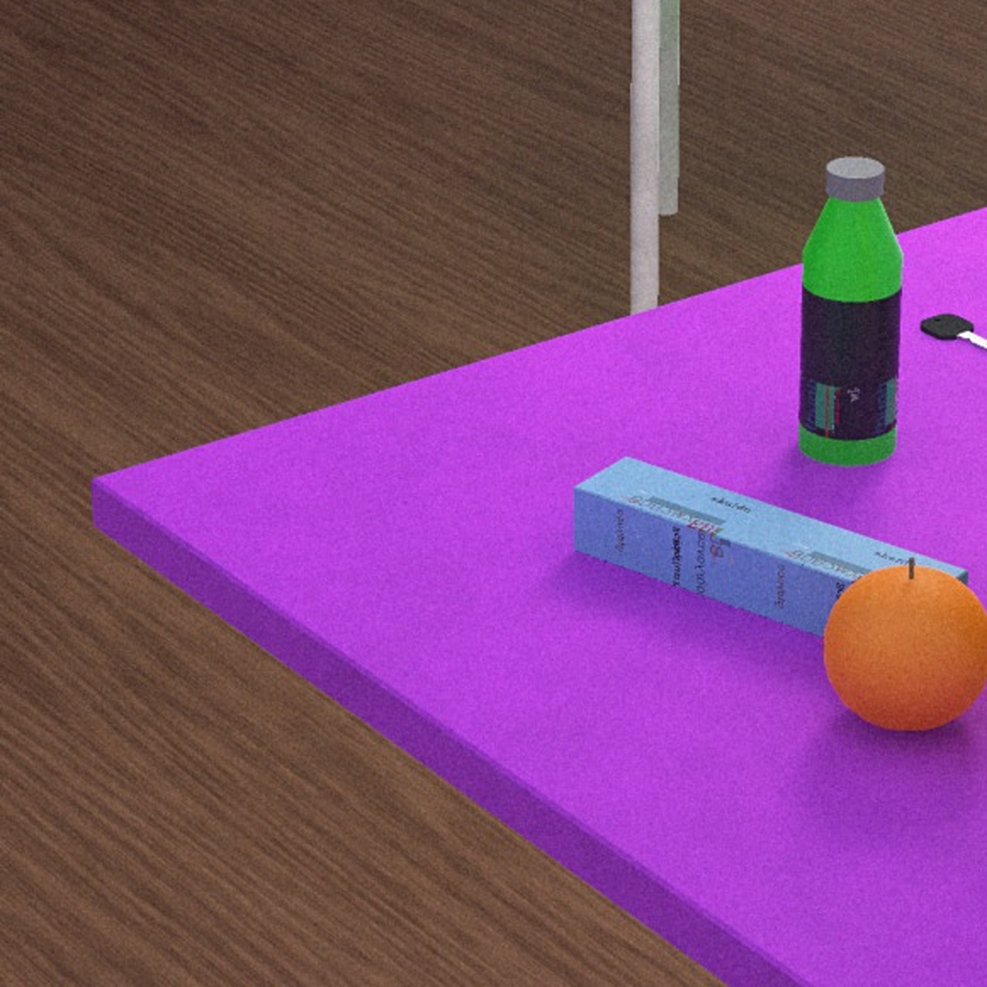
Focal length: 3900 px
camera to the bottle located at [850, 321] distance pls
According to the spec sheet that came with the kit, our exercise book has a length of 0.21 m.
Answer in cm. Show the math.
Physical span ~ 16.6 cm
Endpoints: (846, 465), (855, 157)
Span in pixels = sqrt((855 - 846)**2 + (465 - 157)**2) = 308 px
Distance = focal length * physical span / span in pixels = 3900 * 16.6 / 308 = 210.2 cm
